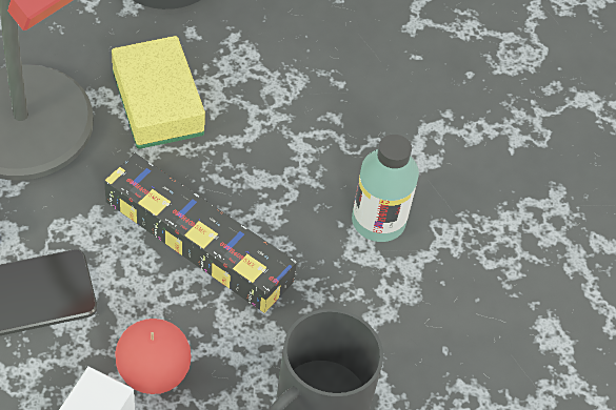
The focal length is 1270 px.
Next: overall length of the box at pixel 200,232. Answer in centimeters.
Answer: 20.6 cm, roughly.
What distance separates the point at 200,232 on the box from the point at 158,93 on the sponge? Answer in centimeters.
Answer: I get 17.9 cm.
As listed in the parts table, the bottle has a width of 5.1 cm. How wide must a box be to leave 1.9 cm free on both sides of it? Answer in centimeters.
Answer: It works out to 8.9 cm.
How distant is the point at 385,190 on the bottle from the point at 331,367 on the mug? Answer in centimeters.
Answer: It comes to 17 cm.
